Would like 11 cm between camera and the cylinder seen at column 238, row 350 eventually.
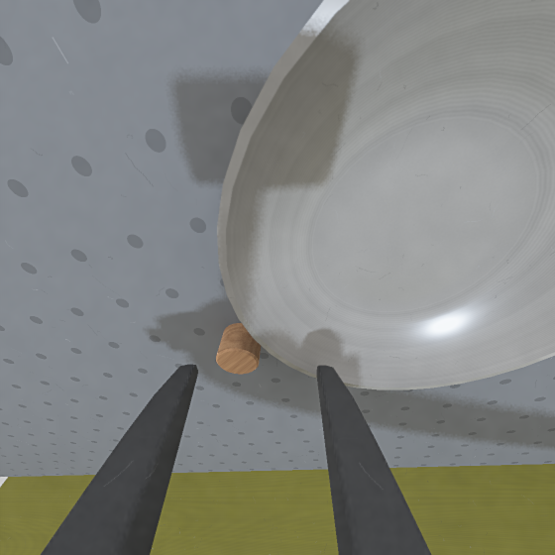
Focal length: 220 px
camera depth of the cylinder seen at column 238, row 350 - 13 cm
